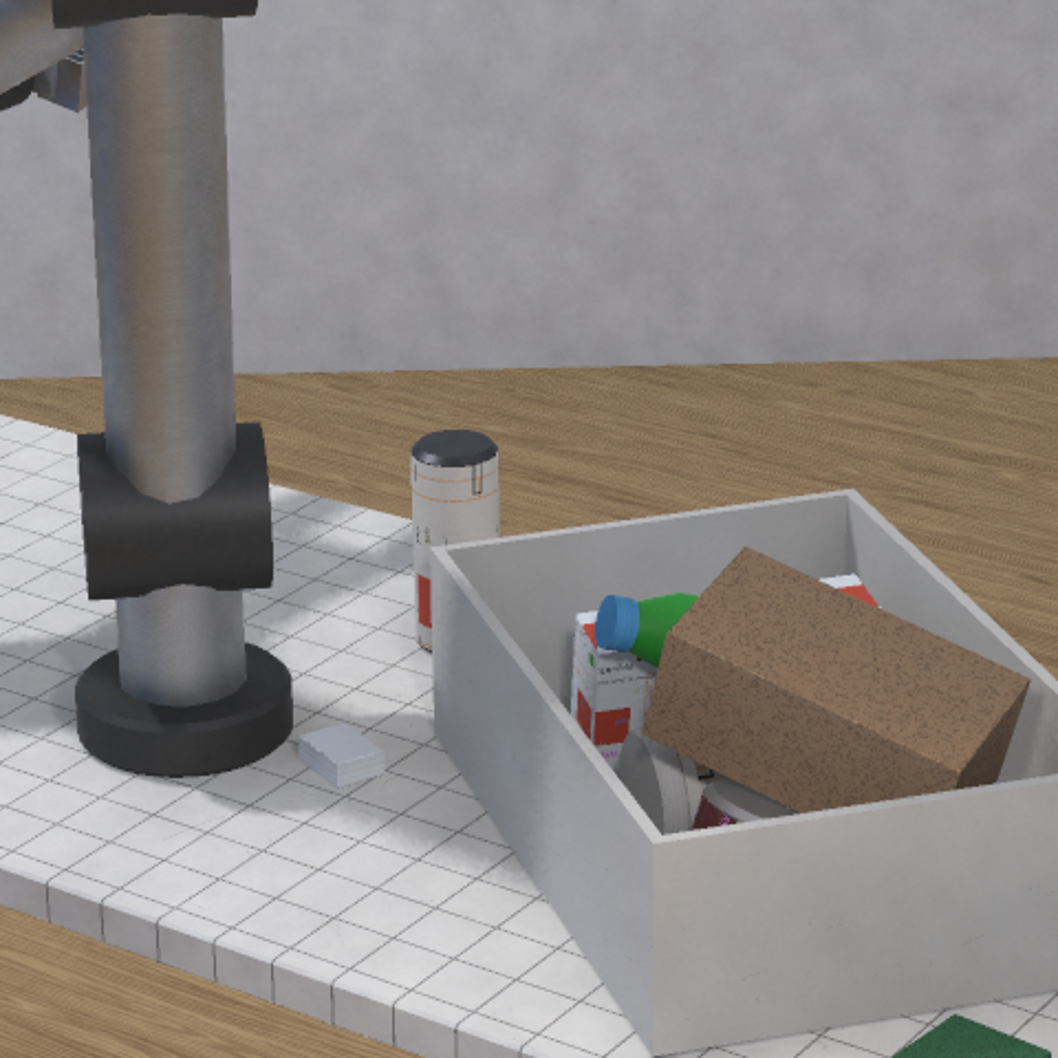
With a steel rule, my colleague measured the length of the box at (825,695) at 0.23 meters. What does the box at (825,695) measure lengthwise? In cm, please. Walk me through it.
Real size ≈ 23.0 cm, as given
No estimate is needed, so the answer is 23.0 cm.
